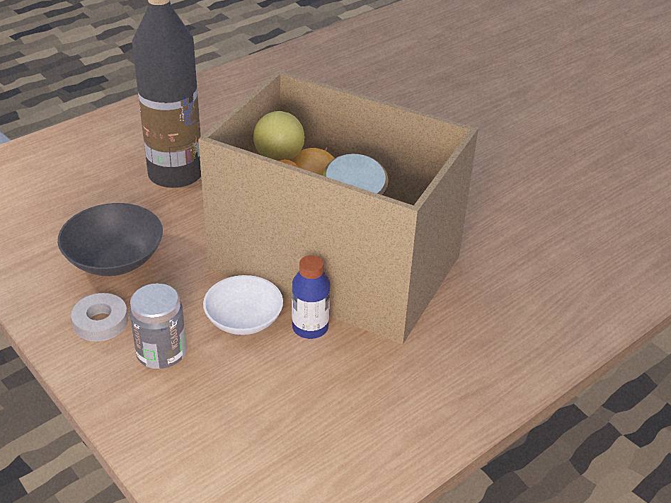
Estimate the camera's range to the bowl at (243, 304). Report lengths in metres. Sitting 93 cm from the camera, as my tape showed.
0.93 meters
